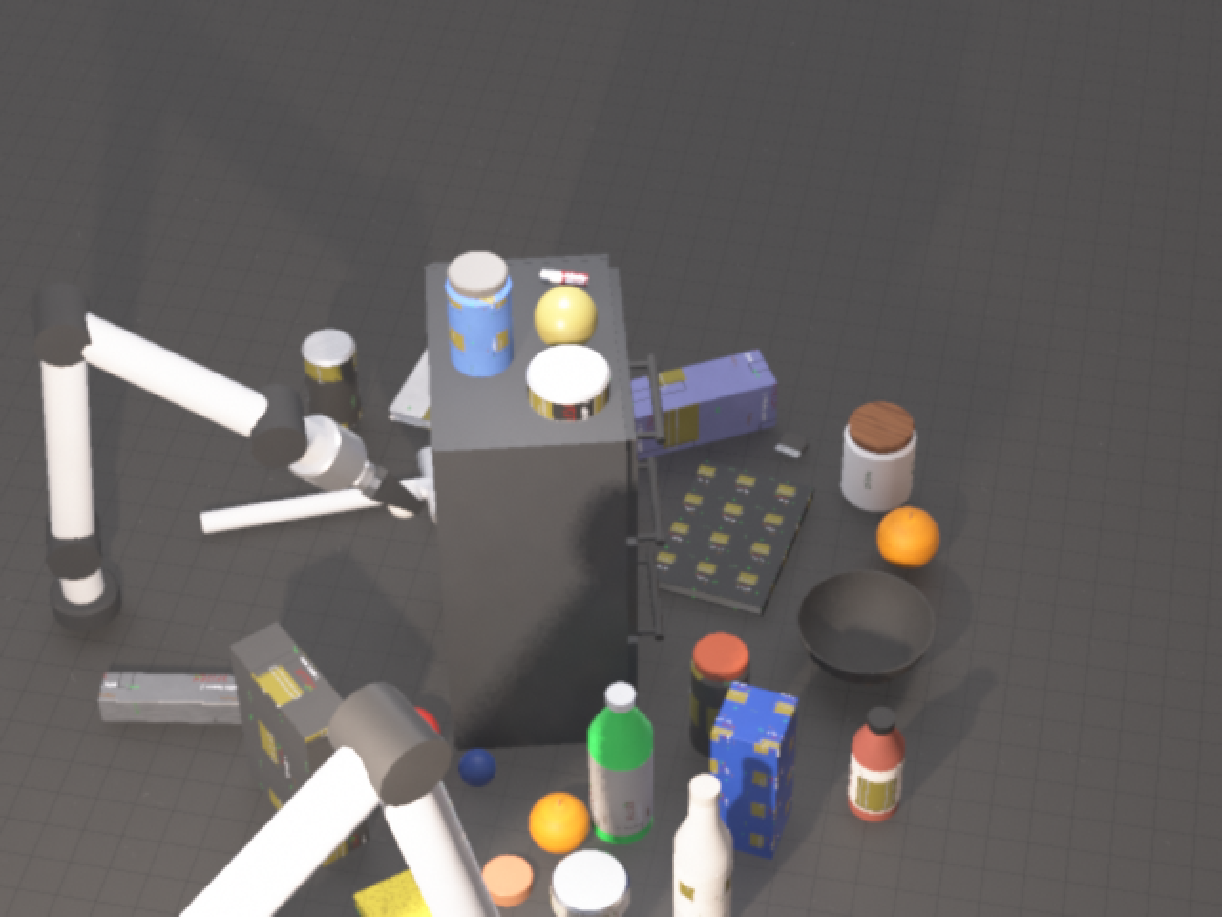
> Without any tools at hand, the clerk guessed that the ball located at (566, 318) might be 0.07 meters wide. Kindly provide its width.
The width of the ball located at (566, 318) is 0.06 meters.
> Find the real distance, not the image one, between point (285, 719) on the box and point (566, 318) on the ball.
A string stretched from point (285, 719) on the box to point (566, 318) on the ball would measure 0.51 meters.
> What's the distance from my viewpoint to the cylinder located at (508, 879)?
The scene depth at the cylinder located at (508, 879) is 2.96 meters.
